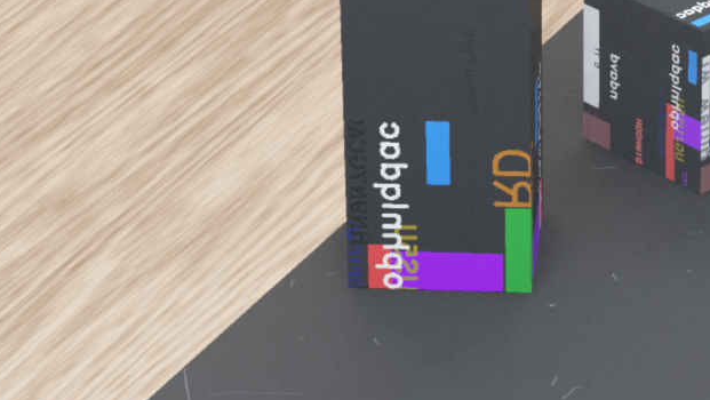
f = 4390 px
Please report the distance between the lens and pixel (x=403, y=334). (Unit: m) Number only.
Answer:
1.6
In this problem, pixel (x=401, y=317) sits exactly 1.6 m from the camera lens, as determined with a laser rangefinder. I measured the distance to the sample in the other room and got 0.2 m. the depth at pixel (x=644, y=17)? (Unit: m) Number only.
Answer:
1.7
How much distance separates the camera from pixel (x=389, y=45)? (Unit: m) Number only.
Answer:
1.6
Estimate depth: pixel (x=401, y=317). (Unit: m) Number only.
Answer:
1.6
